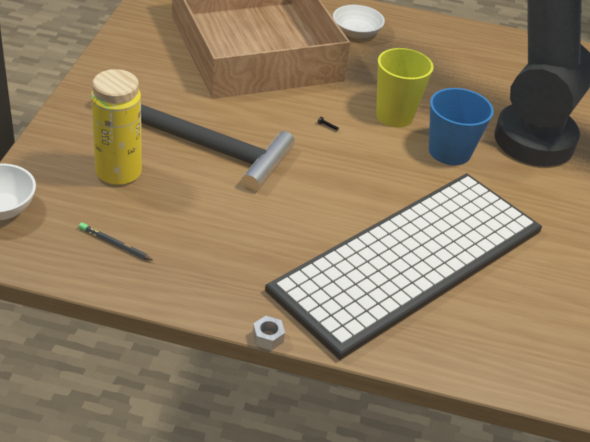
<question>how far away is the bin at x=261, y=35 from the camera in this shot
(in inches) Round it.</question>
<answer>61 in</answer>
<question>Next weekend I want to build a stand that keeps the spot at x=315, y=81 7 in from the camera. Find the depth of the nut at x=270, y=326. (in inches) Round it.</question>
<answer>43 in</answer>
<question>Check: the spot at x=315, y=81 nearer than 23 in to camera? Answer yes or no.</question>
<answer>no</answer>
